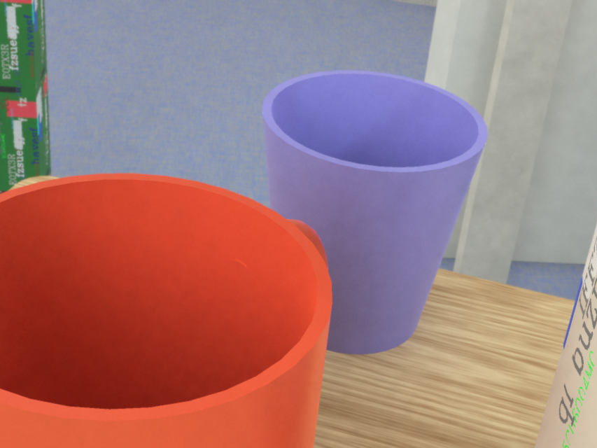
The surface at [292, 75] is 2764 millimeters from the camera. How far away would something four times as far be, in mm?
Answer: 11056 millimeters.
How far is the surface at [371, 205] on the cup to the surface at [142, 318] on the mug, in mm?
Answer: 87 millimeters.
